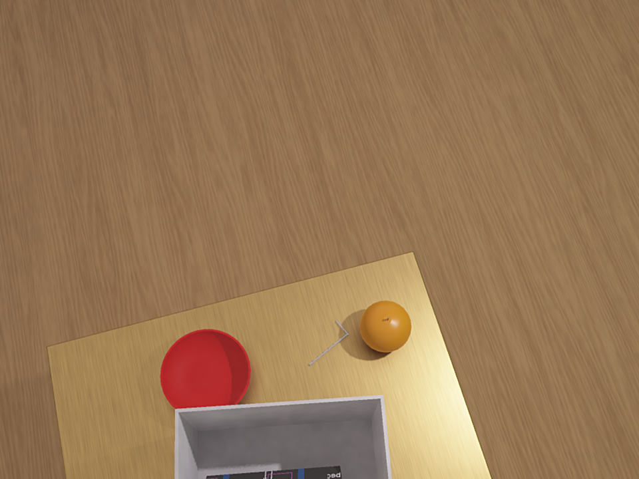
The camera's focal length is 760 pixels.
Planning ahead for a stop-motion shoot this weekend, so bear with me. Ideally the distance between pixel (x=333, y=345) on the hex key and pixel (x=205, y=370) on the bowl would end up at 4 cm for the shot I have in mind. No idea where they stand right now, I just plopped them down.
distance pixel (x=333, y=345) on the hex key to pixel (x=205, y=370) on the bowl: 19.4 cm.
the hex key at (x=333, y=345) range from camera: 114.5 cm.
